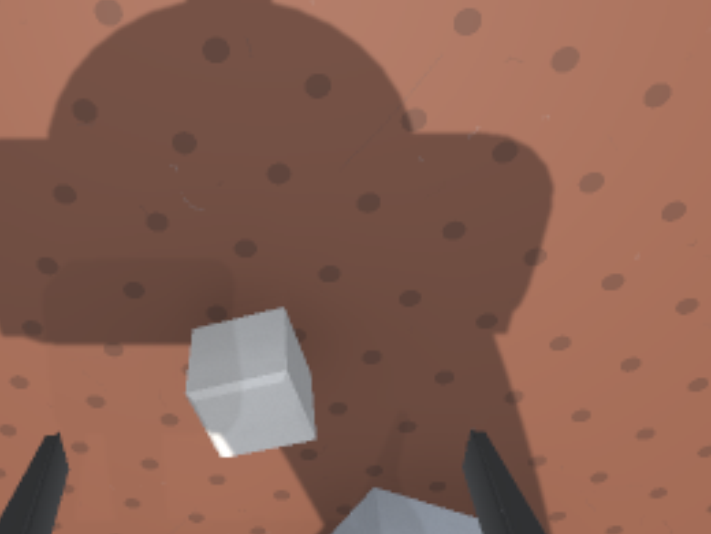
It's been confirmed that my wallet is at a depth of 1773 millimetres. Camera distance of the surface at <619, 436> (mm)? 205 millimetres.
